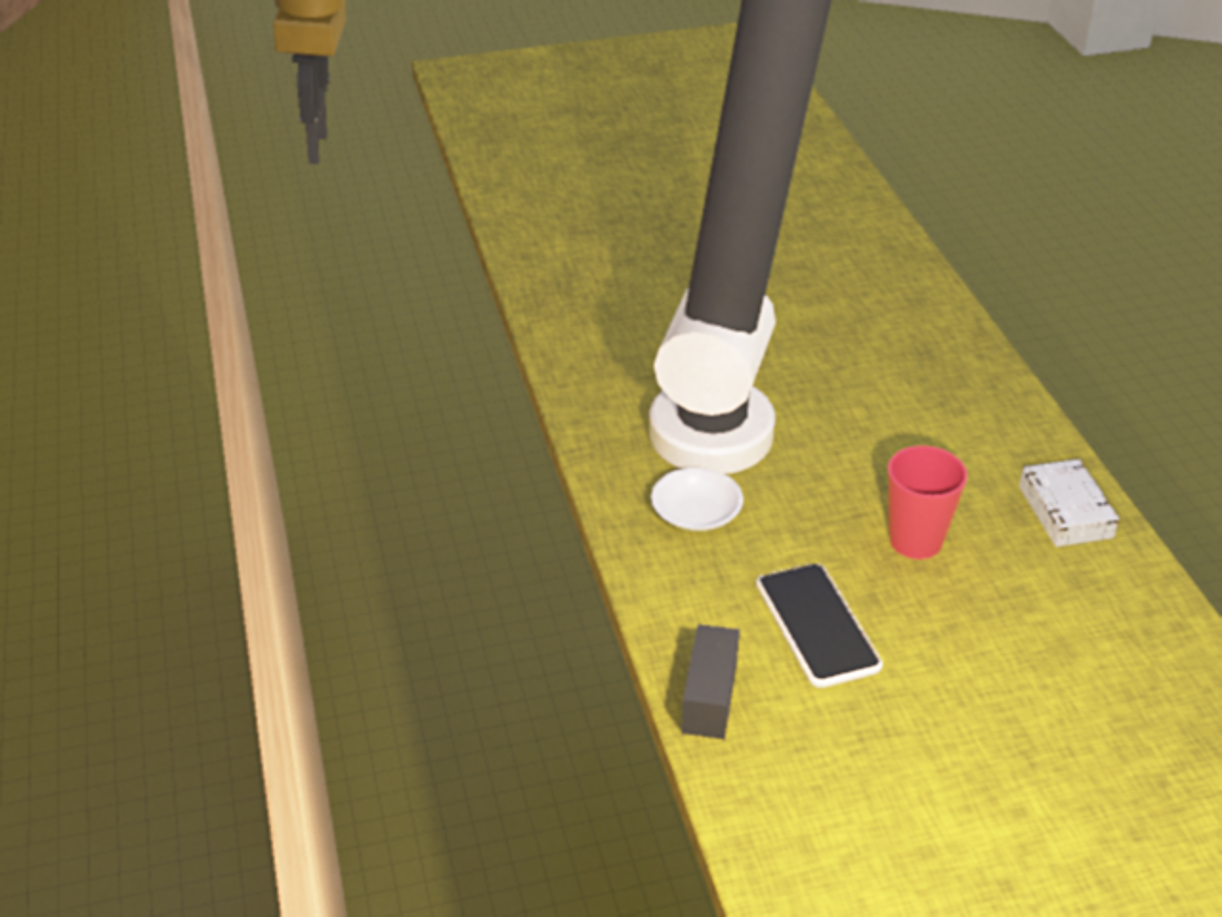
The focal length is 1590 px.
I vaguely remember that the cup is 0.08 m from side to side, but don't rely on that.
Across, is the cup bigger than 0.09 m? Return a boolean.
false
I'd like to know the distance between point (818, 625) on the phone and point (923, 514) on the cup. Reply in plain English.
The distance is about 0.15 m.
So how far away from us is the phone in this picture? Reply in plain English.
It's roughly 1.5 m from the lens.
